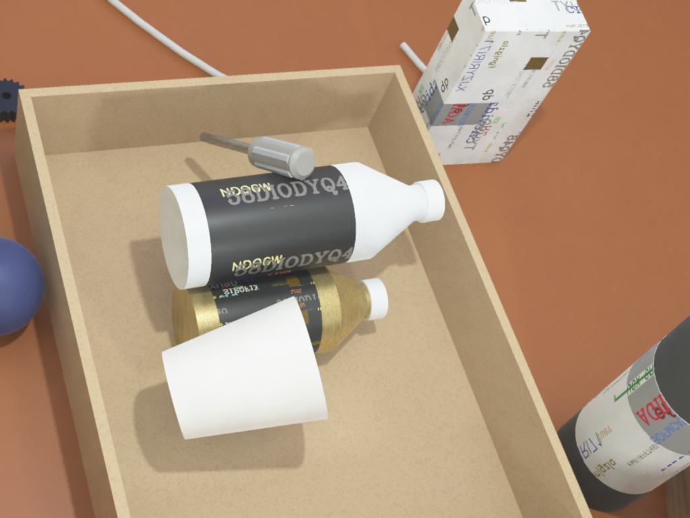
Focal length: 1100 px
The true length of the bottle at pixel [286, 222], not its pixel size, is 20 centimeters.
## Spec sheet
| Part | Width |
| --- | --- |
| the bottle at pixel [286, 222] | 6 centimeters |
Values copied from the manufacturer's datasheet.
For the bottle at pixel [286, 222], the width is 6 centimeters.
